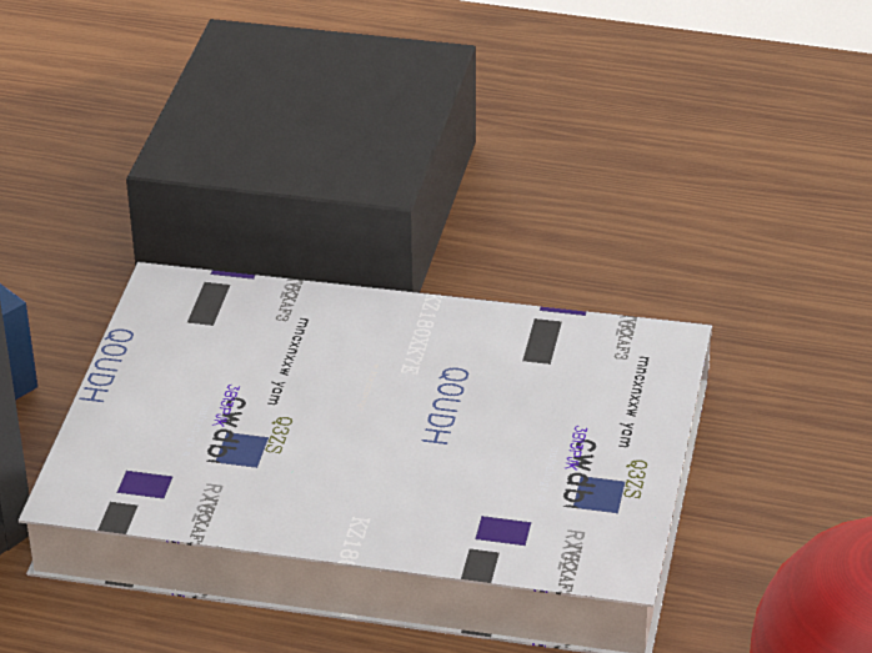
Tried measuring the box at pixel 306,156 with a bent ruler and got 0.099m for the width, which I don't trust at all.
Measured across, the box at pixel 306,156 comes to 0.119m.
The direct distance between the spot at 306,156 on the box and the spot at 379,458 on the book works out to 0.141m.
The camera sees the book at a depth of 0.846m.
